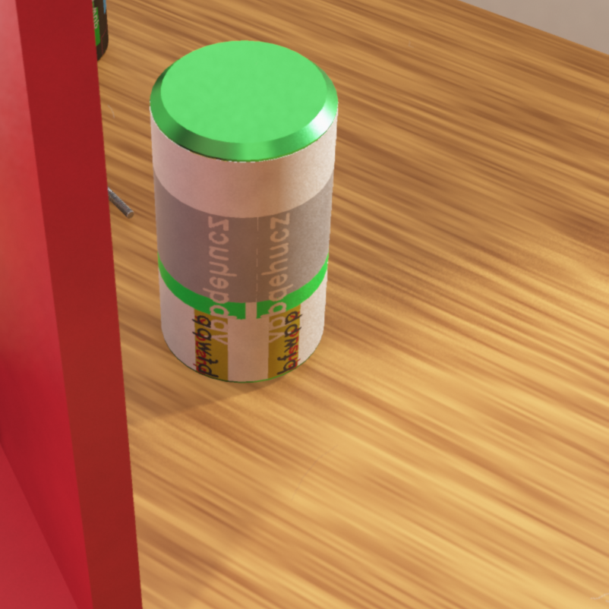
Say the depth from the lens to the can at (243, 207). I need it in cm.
49.6
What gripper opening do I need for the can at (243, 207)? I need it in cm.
6.4
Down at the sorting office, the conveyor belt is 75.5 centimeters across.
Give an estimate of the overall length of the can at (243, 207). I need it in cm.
13.2
